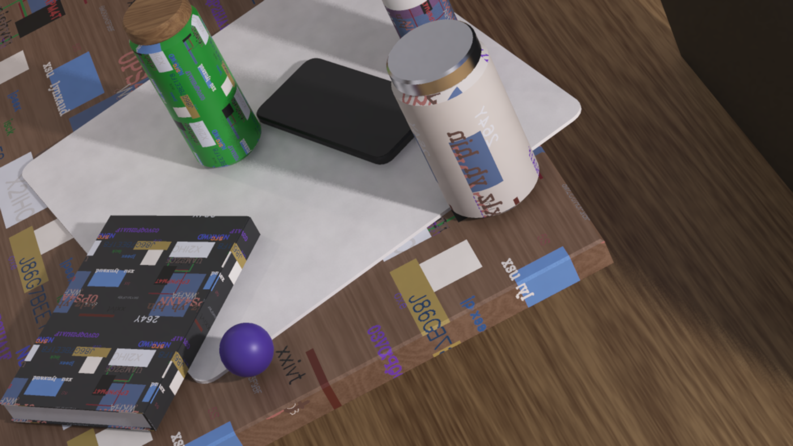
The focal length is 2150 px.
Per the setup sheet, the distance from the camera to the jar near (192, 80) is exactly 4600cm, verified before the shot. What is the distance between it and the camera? 4600cm can't be right. It looks like about 170cm.
